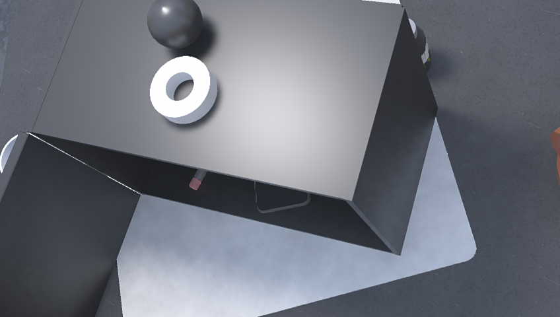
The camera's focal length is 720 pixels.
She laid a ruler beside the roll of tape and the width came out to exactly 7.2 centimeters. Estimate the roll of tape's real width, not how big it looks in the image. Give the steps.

Real span = 7.2 cm (given)
Answer: 7.2 cm
